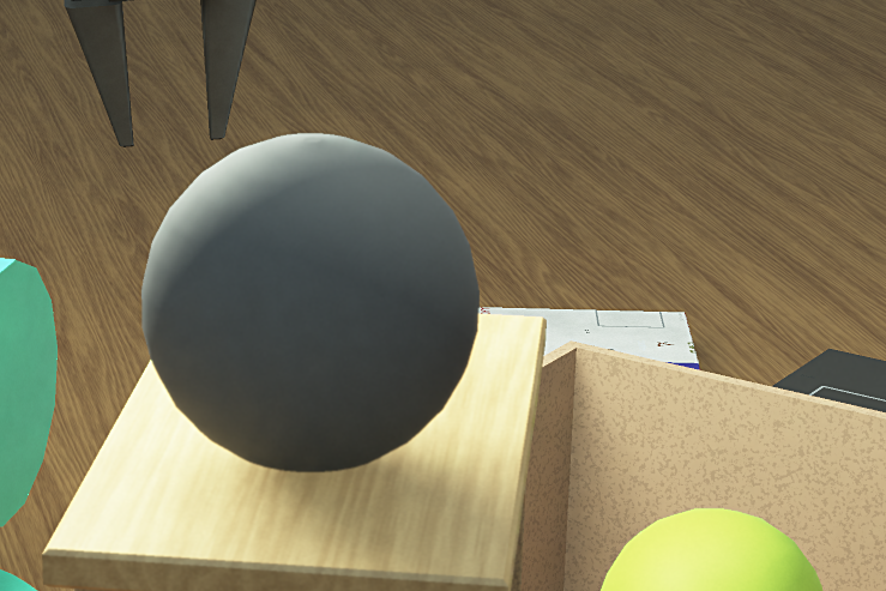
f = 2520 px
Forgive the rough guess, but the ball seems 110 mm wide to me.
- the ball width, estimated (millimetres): 65
